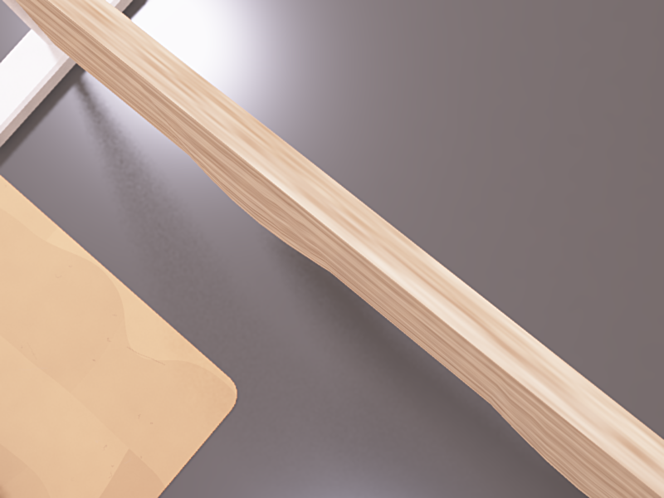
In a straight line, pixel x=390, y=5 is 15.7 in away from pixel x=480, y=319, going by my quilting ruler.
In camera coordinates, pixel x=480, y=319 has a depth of 13.7 in.
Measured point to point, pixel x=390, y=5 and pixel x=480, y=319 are 15.7 in apart.
